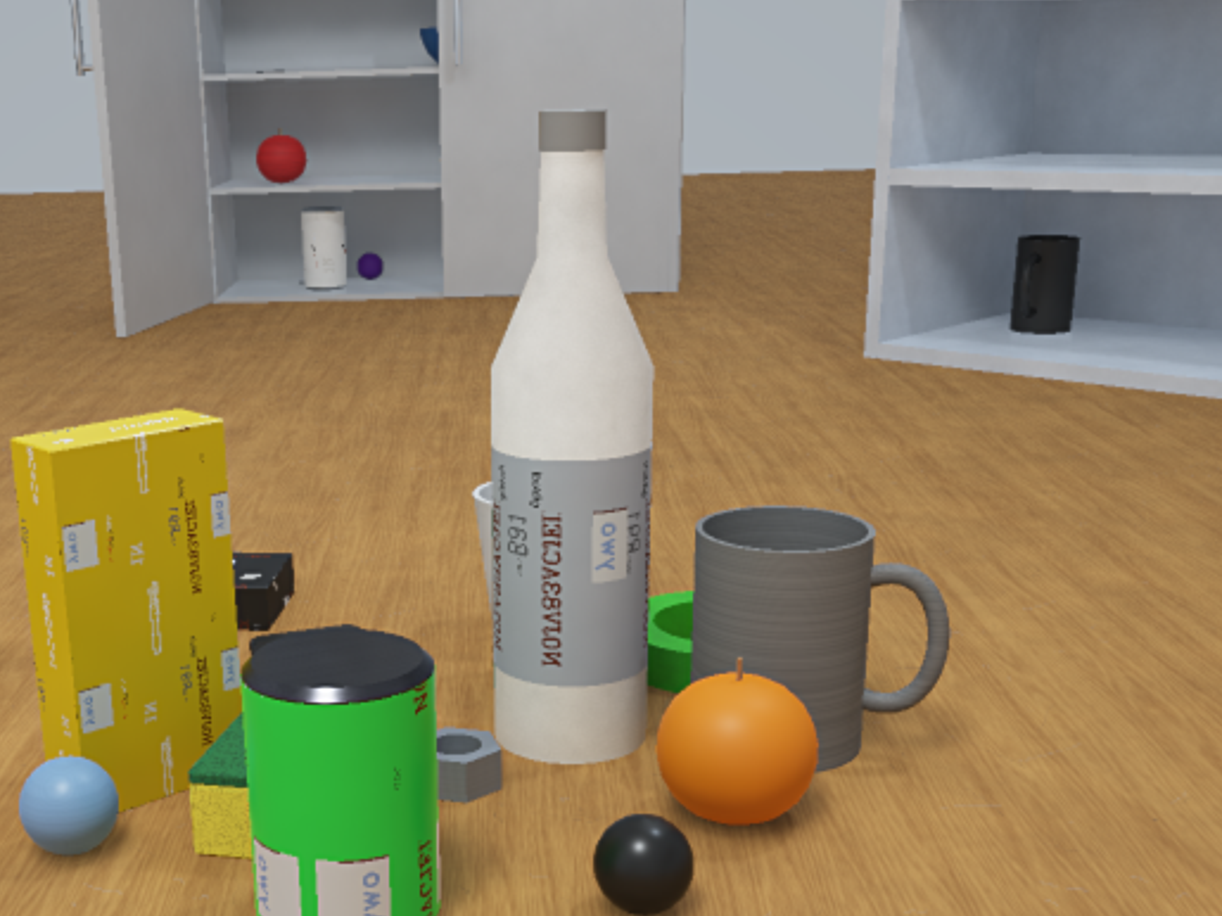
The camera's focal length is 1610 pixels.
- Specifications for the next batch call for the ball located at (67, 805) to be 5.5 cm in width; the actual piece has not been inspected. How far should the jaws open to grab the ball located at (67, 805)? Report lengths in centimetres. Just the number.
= 4.1
